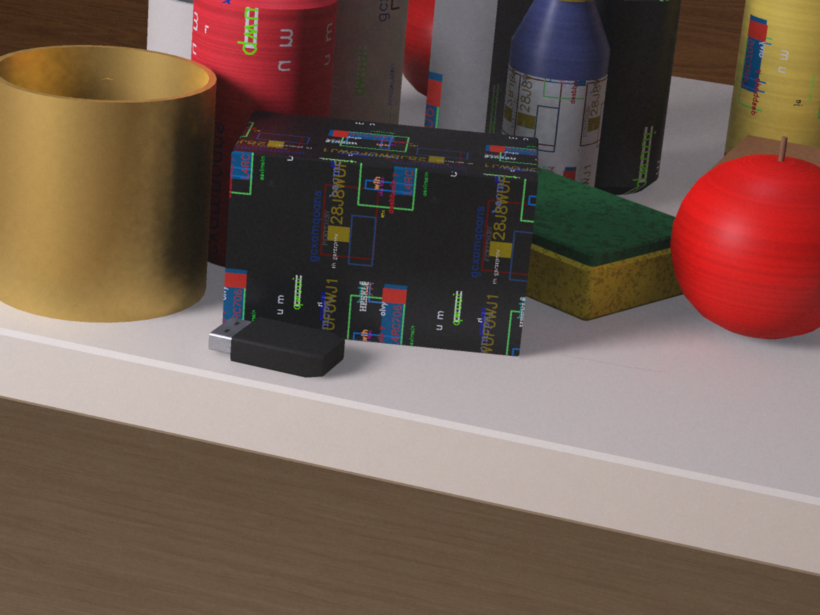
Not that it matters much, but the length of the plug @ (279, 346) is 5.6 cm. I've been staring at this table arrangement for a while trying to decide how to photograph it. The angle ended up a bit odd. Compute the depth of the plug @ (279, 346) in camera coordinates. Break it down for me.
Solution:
Actual span = 5.6 cm (from the question)
Edges: (211, 331), (342, 360)
Span in the image = √((342 - 211)² + (360 - 331)²) = 134 px
Focal length ≈ 2040 px
Distance from the camera = focal length · actual span / span in the image = 2040 · 5.6 / 134 = 85.3 cm
